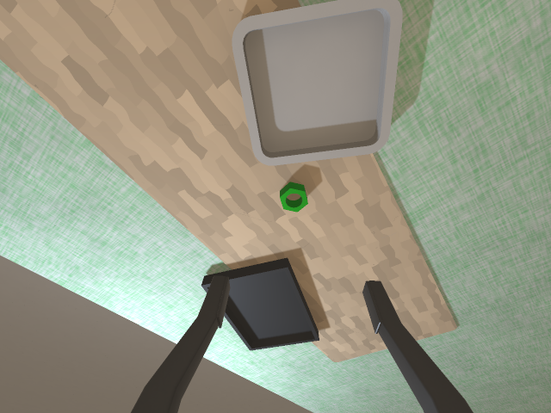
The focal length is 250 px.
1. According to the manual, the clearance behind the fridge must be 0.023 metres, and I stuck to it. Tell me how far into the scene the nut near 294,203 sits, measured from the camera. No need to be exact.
Roughly 0.26 metres
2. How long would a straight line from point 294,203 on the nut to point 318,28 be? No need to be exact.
Roughly 0.15 metres
